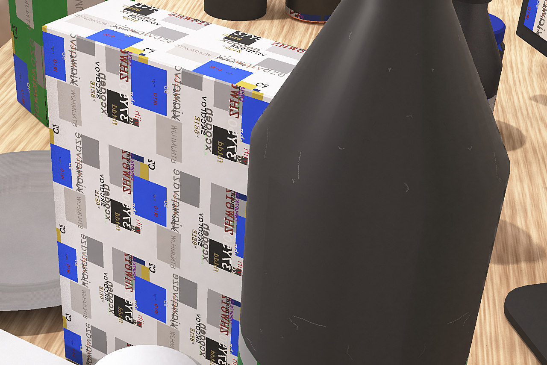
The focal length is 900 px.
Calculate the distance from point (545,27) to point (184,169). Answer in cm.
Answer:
36.2 centimeters
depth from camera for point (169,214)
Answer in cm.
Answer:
44.4 centimeters
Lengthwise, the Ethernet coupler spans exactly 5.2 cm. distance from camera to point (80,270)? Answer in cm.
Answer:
50 centimeters
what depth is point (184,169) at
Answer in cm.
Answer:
42.6 centimeters
